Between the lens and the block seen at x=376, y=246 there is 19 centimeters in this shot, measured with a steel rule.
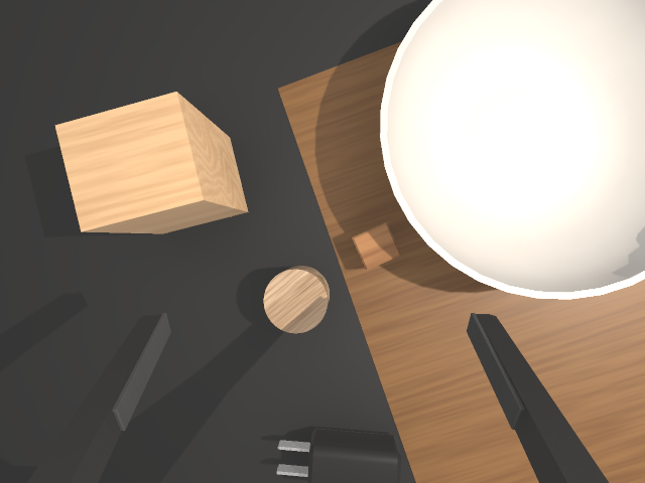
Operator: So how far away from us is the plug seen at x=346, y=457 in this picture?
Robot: 18.4 centimeters
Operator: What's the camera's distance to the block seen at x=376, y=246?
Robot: 19 centimeters
